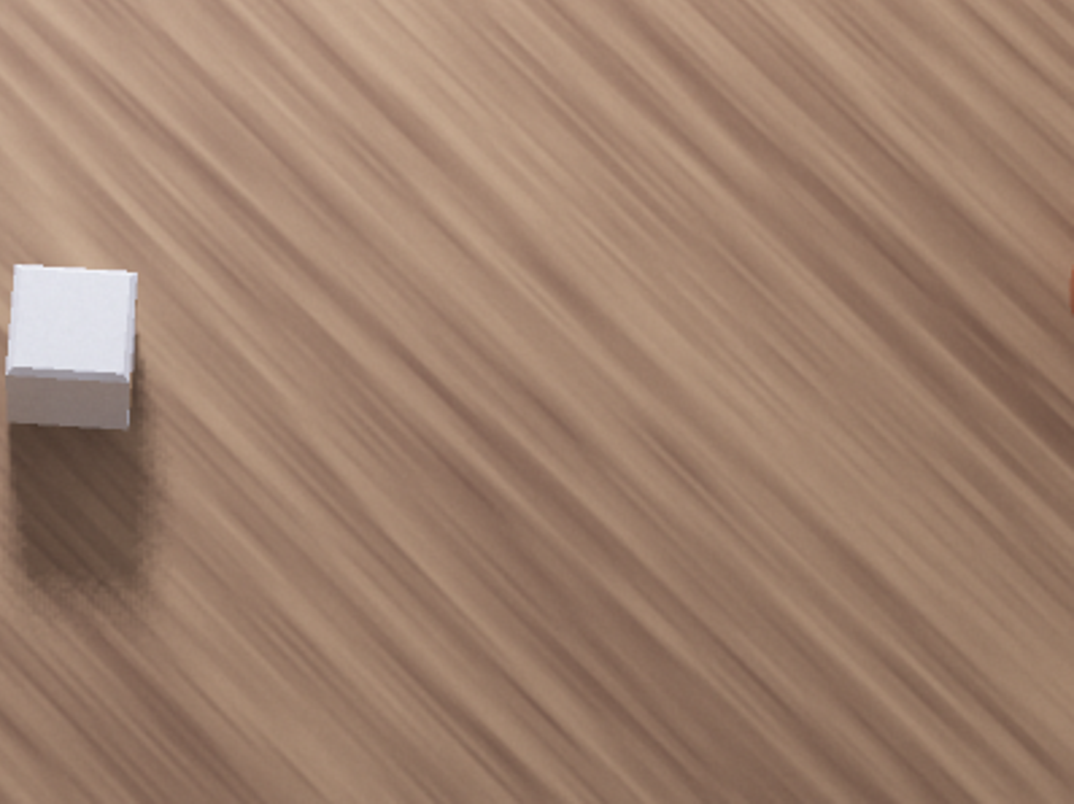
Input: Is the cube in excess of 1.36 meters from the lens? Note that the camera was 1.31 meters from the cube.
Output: nope
